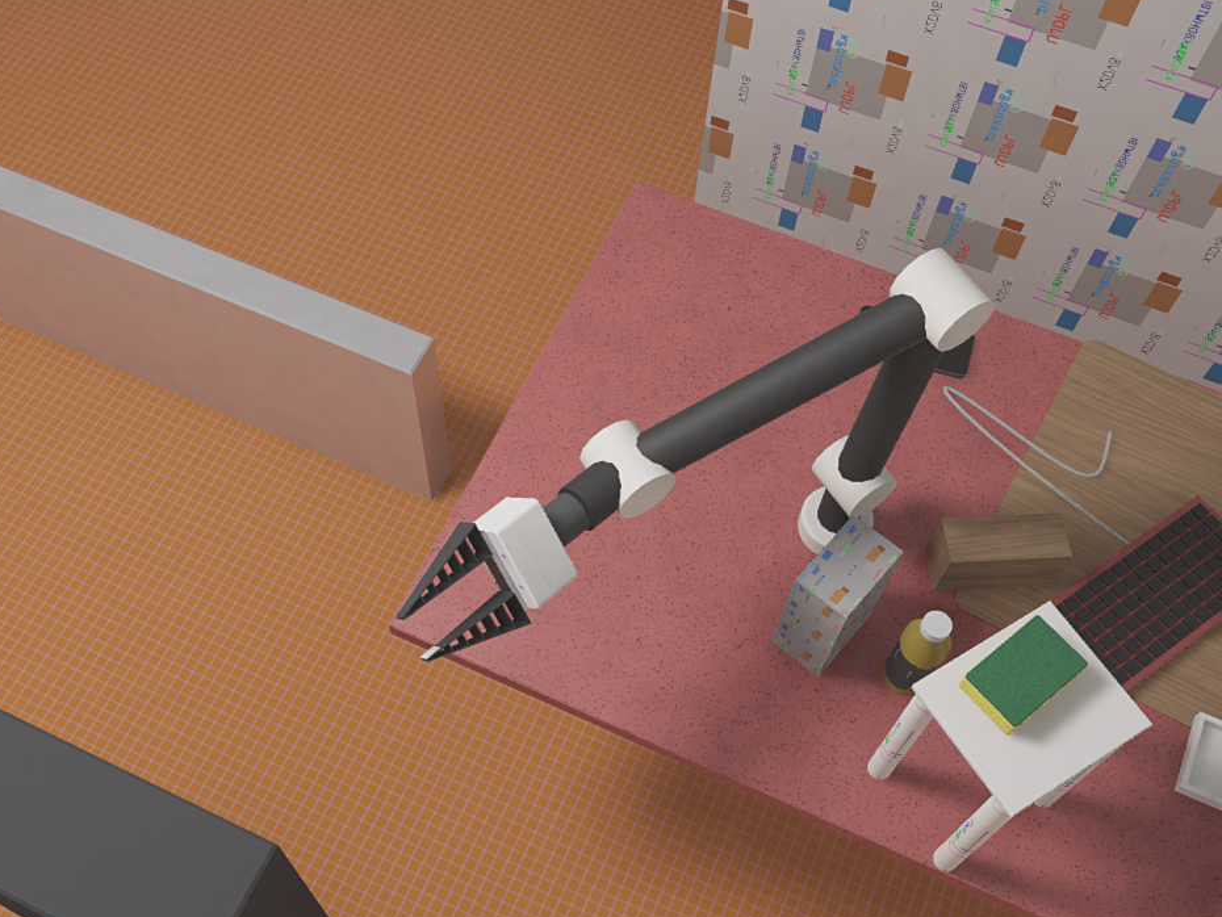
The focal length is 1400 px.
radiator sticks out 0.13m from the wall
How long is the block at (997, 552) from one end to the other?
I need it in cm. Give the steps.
Depth ≈ 159.1 cm
Edge pixels: (927, 555), (1068, 548)
Size in pixels = √((1068 − 927)² + (555 − 548)²) = 141 px
True size = depth × size in pixels ÷ focal length = 159.1 × 141 ÷ 1400 = 16.0 cm
